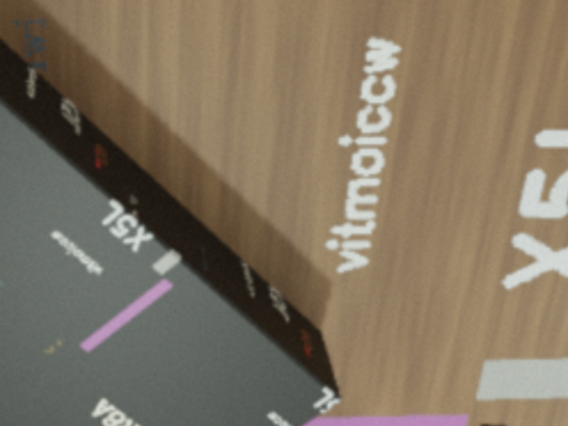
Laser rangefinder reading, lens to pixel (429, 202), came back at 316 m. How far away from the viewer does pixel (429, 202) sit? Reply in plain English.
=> I think there's been a mix-up: it looks like 316 mm, not 316 m.
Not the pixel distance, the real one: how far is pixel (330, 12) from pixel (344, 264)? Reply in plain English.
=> Close to 76 mm.
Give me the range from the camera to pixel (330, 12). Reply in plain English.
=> Maybe 281 mm.
